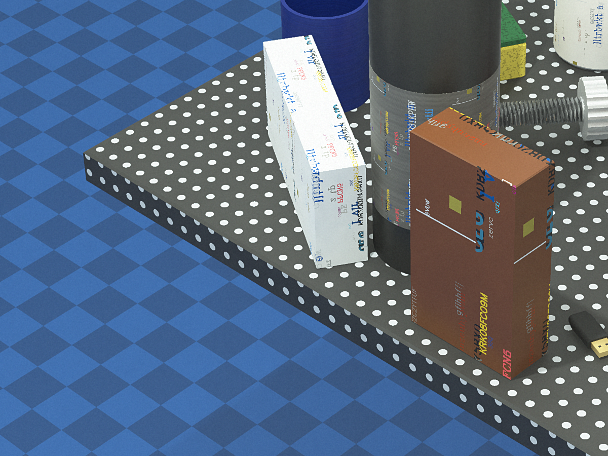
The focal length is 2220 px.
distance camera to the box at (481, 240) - 141 cm
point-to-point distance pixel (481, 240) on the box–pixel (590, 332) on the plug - 12 cm
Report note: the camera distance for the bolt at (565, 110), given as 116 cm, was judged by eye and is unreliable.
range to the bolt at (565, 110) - 166 cm
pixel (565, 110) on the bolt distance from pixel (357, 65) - 16 cm
